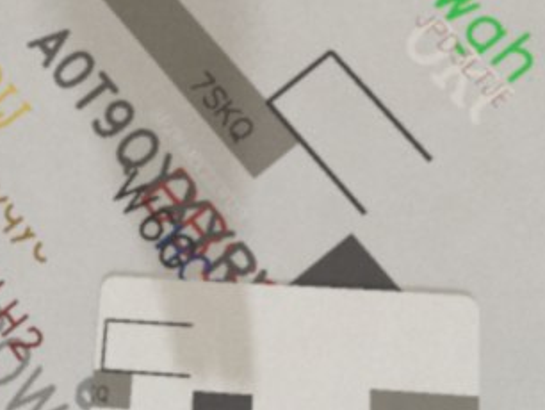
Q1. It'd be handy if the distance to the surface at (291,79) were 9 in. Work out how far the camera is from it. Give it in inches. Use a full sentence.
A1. The surface at (291,79) has a depth from the camera of 7.7 in.

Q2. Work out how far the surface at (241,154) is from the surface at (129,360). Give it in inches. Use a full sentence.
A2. The Euclidean distance from the surface at (241,154) to the surface at (129,360) measures 2.2 in.

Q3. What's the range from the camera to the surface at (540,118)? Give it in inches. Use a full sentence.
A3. The depth at the surface at (540,118) is 7.6 in.

